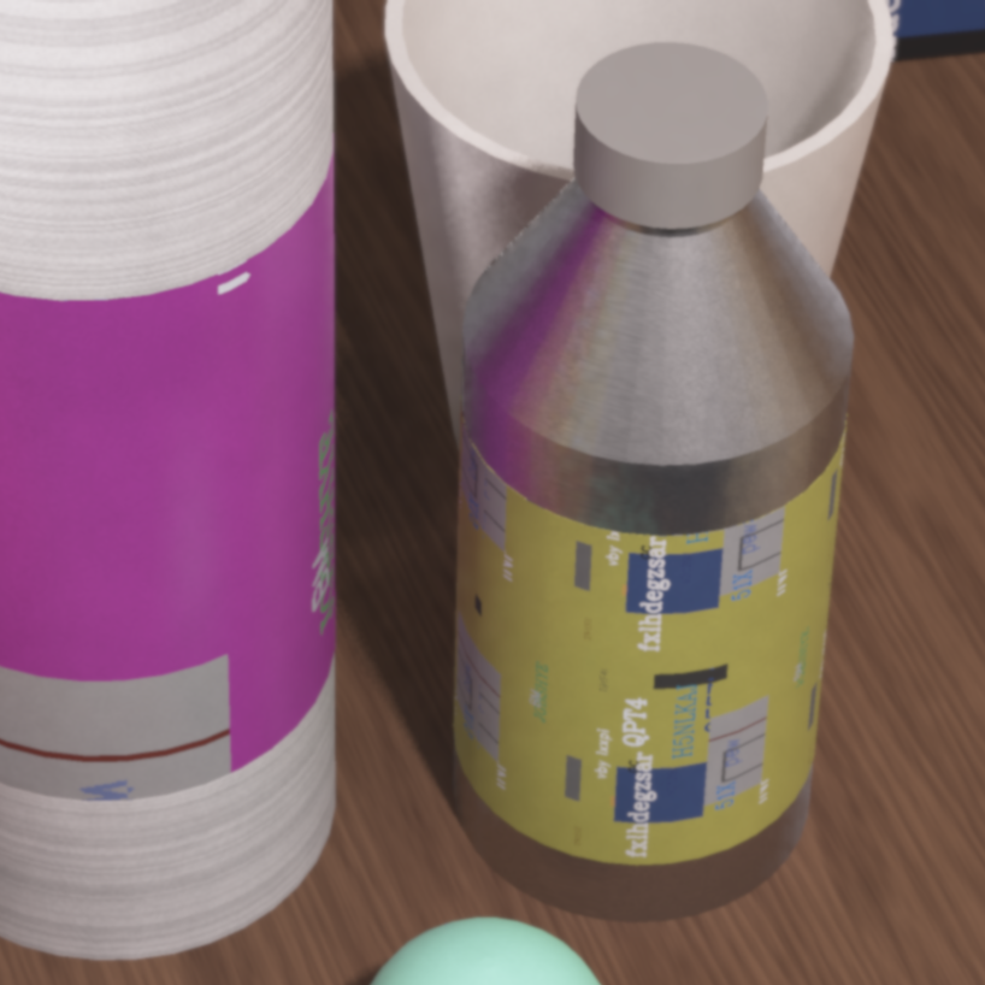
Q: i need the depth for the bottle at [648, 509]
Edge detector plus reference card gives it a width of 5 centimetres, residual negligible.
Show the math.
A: True size ≈ 5.0 cm, as given
Edges: (459, 475), (839, 488)
Size in pixels = √((839 - 459)² + (488 - 475)²) = 380 px
Focal length ≈ 4830 px
Depth = focal length · true size / size in pixels = 4830 · 5.0 / 380 = 63.6 cm
